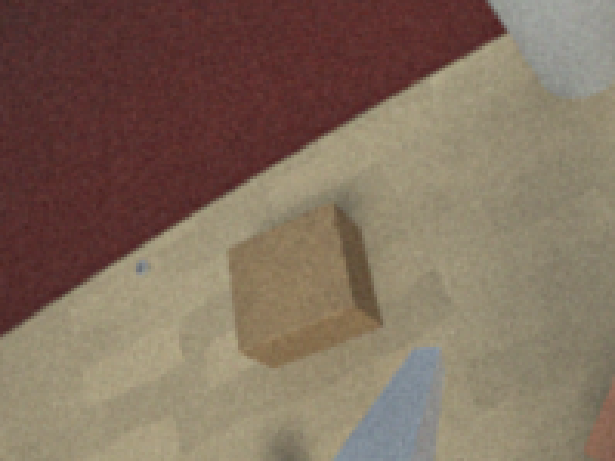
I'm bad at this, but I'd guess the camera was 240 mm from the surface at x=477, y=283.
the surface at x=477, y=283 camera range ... 333 mm
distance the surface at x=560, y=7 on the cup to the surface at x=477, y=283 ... 137 mm
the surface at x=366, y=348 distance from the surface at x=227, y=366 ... 87 mm
